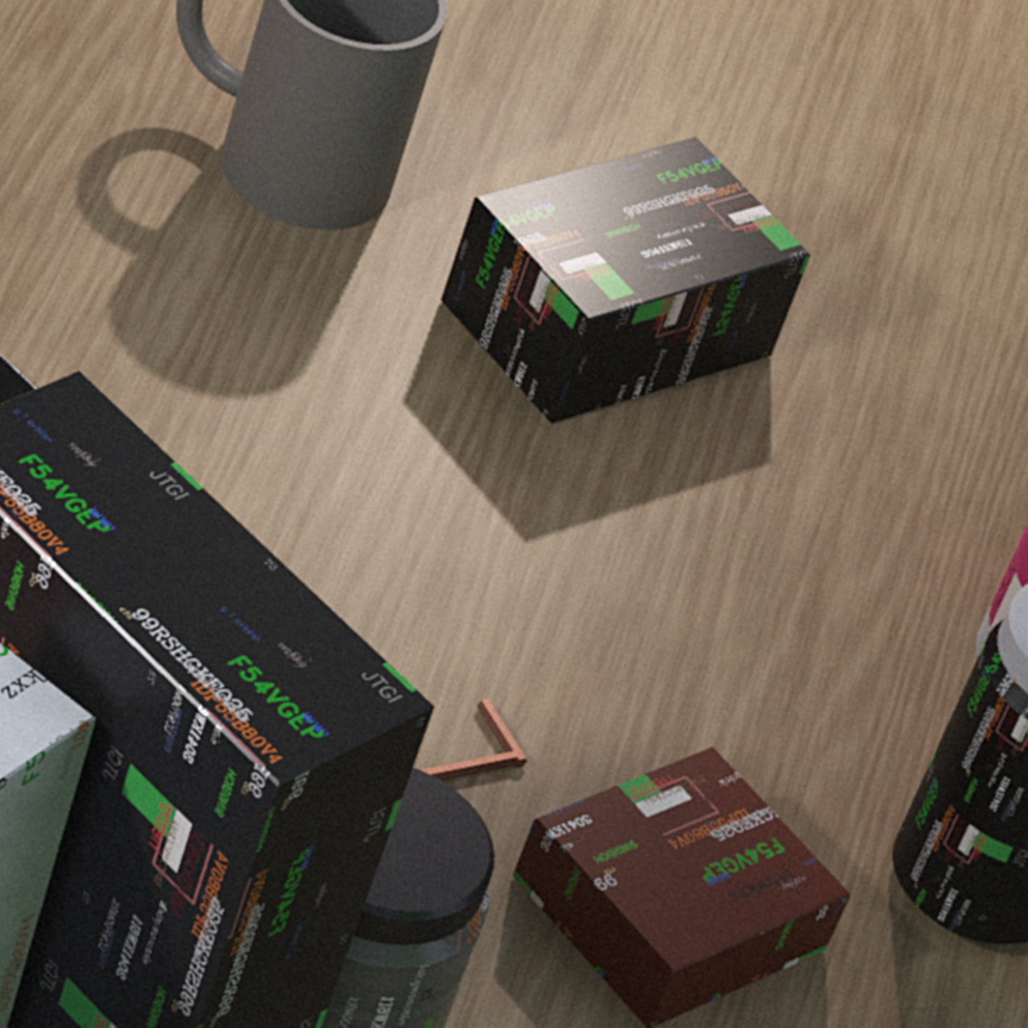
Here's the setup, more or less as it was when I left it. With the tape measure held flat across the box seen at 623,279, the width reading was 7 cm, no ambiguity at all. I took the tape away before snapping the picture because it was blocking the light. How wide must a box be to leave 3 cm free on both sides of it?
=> 13 cm
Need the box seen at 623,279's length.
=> 10 cm
